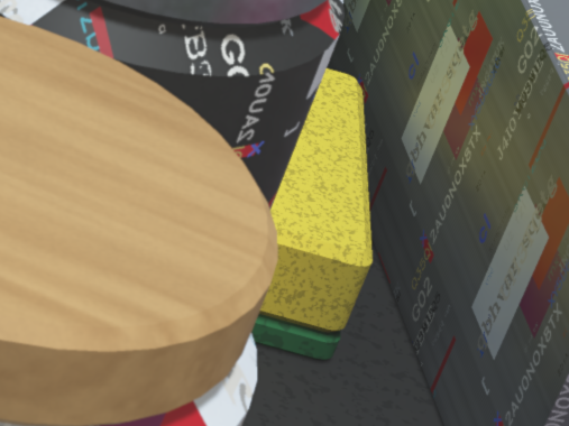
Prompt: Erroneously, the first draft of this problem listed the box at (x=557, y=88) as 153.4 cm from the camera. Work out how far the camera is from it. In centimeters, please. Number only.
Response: 59.7

